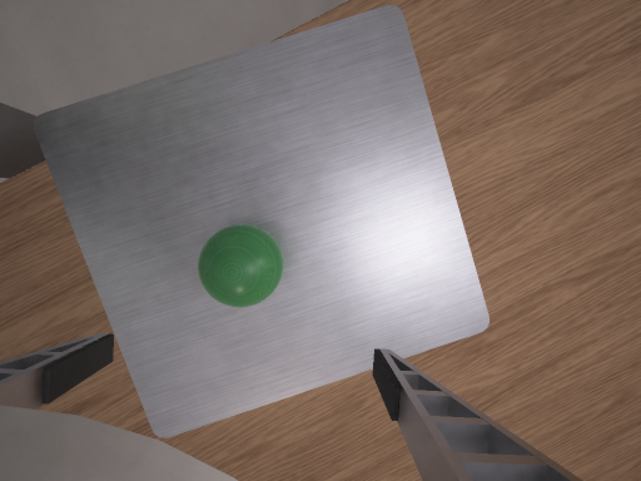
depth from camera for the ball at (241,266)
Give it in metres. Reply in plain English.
The camera sees the ball at (241,266) at a depth of 0.236m.
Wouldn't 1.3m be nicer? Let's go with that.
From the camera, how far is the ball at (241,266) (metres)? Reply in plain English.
The ball at (241,266) has a depth from the camera of 0.236m.
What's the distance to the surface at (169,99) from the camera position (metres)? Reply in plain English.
The surface at (169,99) sits 0.293m from the camera.
